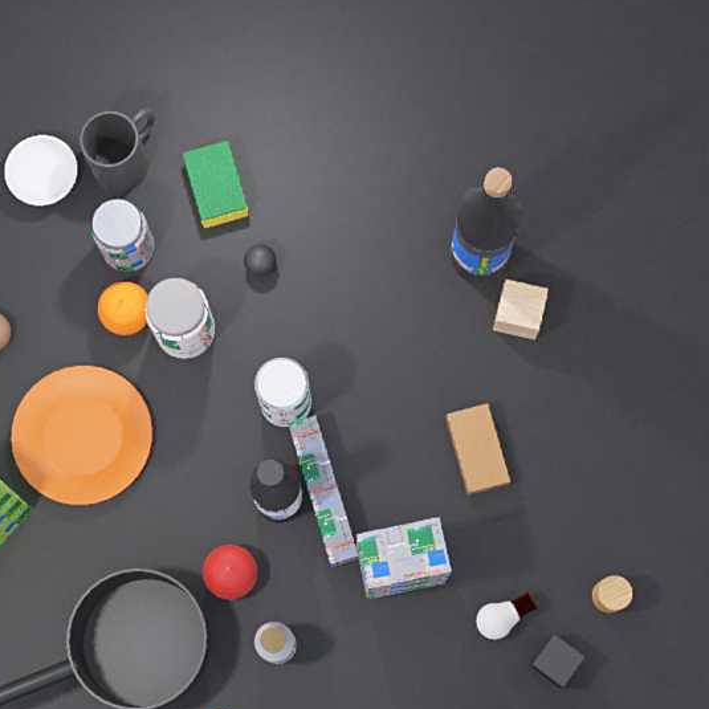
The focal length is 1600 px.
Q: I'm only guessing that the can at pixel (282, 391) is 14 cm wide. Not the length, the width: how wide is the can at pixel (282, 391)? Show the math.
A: Depth ≈ 196.5 cm
Endpoints: (258, 400), (307, 383)
Size in pixels = √((307 - 258)² + (400 - 383)²) = 52 px
Real size = depth · size in pixels / focal length = 196.5 · 52 / 1600 = 6.4 cm
